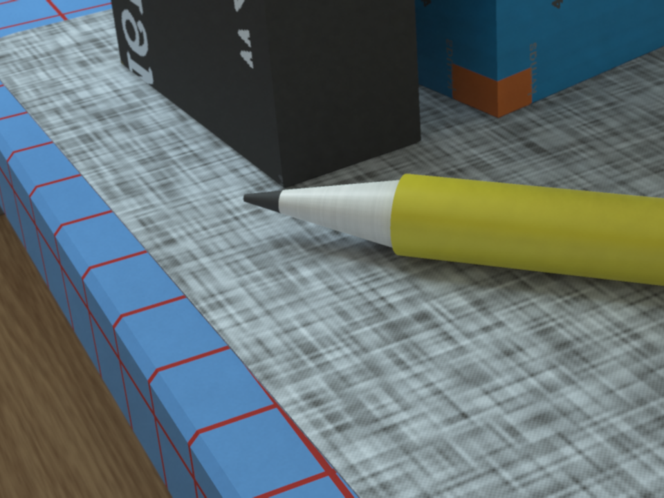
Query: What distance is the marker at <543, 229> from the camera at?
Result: 0.271 m
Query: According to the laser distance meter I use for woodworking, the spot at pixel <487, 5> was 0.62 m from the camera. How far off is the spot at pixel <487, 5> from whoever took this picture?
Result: 0.62 m
